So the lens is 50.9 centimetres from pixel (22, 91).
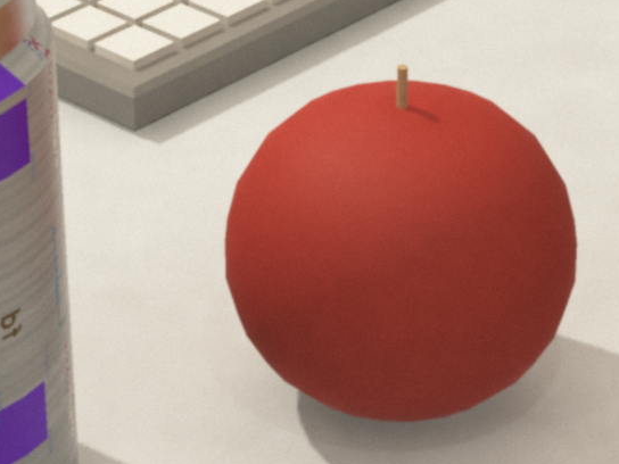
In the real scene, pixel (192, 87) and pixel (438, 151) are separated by 15.8 centimetres, point to point.
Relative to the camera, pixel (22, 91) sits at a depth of 50.9 centimetres.
